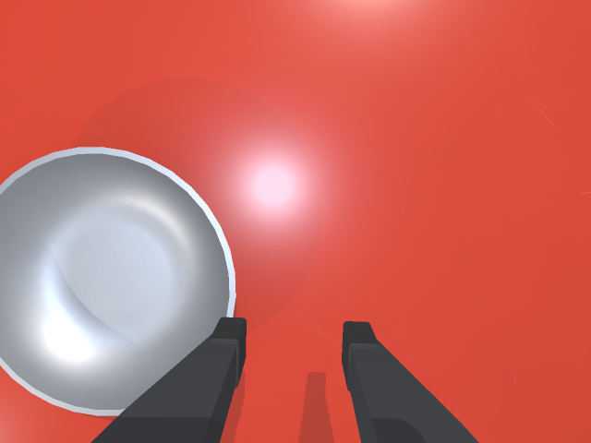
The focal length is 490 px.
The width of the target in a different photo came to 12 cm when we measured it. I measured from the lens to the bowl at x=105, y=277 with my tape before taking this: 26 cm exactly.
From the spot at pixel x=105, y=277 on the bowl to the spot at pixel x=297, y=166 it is 12 cm.
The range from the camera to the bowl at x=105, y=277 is 26 cm.
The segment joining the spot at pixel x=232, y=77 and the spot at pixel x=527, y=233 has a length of 17 cm.
